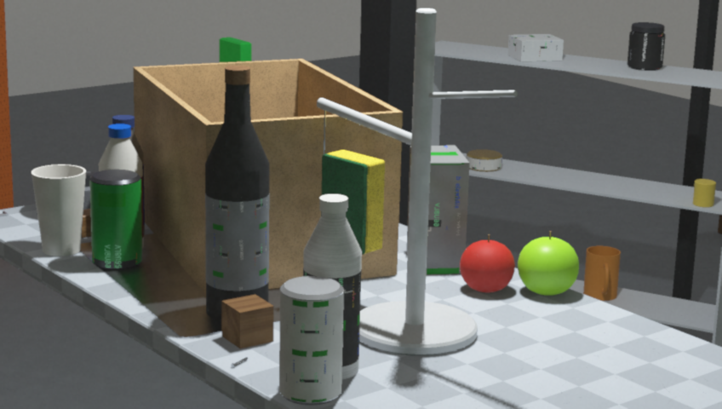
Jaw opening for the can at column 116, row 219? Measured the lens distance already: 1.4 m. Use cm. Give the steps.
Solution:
Distance from the camera ~ 140.0 cm, as given
Edges: (91, 220), (140, 219)
Apparent span = sqrt((140 - 91)**2 + (220 - 219)**2) = 49 px
Focal length ~ 1430 px
True span = distance from the camera * apparent span / focal length = 140.0 * 49 / 1430 = 4.8 cm
